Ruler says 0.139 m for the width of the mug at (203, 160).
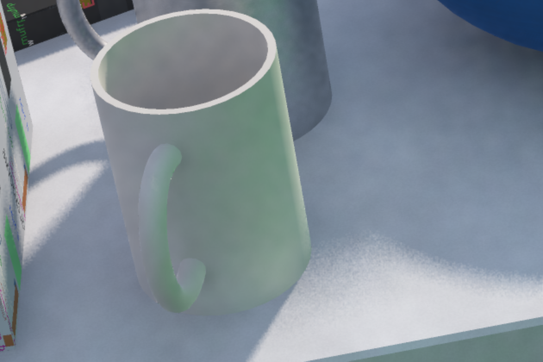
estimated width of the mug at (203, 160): 0.139 m.
